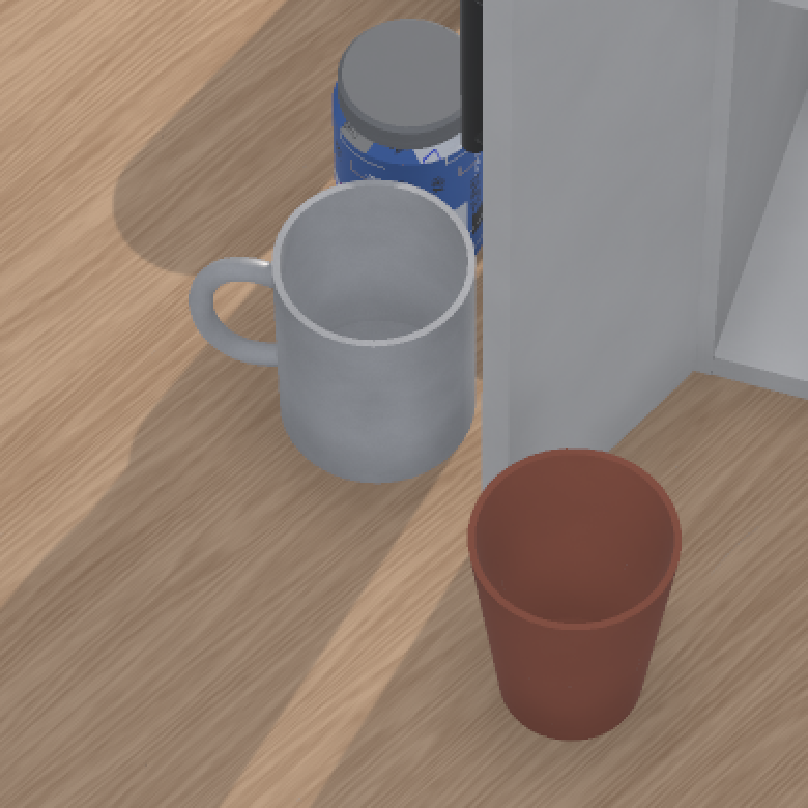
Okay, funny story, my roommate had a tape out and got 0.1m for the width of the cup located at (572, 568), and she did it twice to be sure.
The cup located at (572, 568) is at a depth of 2.75m.
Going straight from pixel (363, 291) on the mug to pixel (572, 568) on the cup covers 0.22m.
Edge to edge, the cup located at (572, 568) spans 0.1m.
